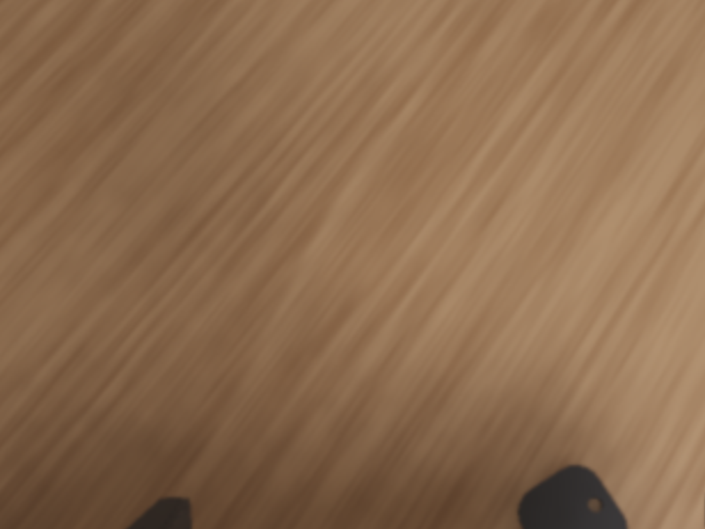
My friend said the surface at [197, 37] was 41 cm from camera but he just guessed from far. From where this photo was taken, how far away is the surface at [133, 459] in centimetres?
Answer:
26 cm
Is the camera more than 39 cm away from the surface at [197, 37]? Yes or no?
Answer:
no
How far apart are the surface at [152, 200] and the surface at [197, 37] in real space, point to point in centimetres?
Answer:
7 cm
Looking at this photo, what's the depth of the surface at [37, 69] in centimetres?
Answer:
32 cm
